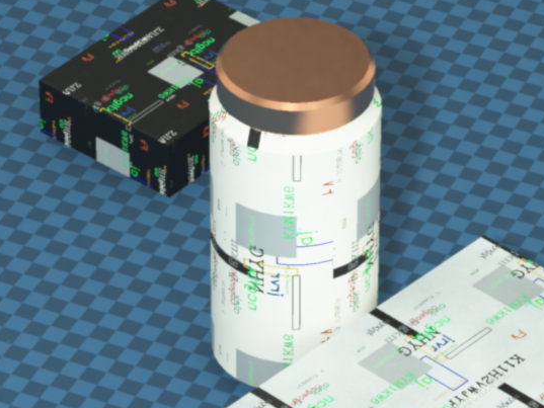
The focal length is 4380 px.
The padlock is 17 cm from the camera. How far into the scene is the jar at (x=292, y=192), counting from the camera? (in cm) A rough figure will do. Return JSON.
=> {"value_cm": 161}
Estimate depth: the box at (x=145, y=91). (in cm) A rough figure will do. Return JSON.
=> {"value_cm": 179}
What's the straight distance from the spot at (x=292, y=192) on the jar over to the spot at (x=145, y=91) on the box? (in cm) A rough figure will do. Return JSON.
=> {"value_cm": 19}
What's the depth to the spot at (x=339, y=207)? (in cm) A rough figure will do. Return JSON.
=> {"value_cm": 162}
